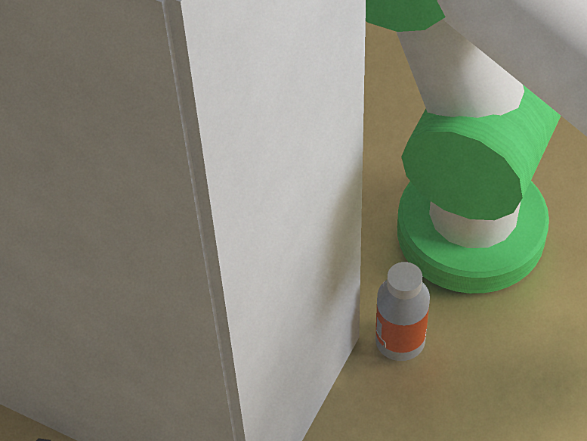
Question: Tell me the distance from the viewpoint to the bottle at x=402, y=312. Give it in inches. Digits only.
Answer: 42

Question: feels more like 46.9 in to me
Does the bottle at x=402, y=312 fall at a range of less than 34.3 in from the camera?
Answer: No

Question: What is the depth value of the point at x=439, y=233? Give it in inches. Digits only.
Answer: 46

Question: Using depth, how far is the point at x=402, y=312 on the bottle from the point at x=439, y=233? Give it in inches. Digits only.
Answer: 5.1

